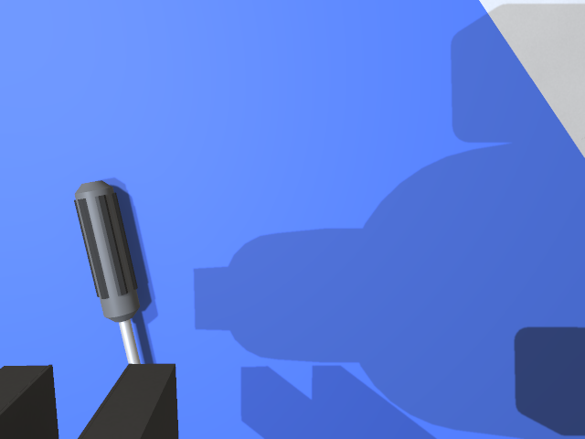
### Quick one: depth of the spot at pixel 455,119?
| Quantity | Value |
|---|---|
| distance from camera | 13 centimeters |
13 centimeters

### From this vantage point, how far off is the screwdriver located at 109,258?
about 12.4 centimeters

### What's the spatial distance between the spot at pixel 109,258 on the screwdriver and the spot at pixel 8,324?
about 4.2 centimeters

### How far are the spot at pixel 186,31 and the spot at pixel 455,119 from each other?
about 7.9 centimeters

